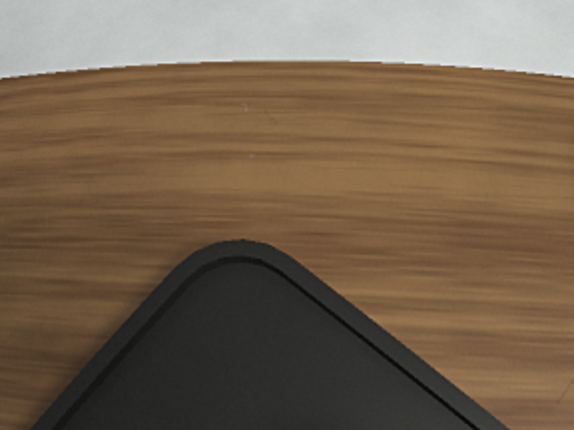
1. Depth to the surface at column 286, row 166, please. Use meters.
Roughly 0.304m.
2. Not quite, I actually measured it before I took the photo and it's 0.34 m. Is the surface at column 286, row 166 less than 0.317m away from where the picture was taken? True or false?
False
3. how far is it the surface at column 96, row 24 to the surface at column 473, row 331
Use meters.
0.315m
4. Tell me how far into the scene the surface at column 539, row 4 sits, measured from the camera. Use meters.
0.383m.
